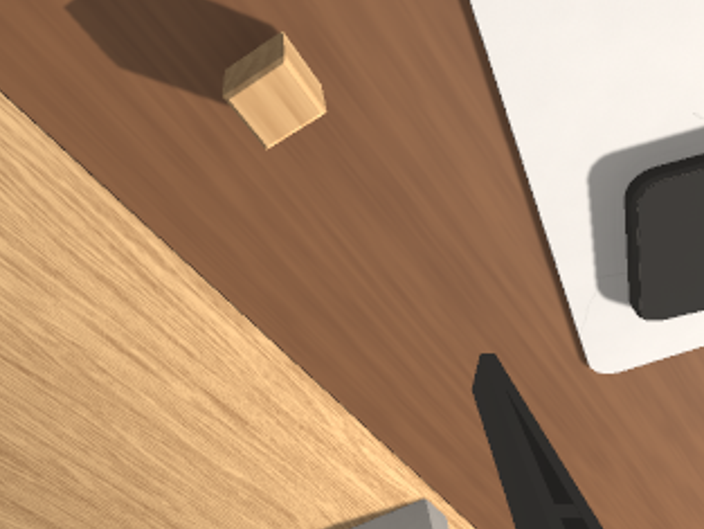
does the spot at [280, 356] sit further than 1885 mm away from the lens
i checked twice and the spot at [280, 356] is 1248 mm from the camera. No.
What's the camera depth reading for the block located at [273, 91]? 146 mm.
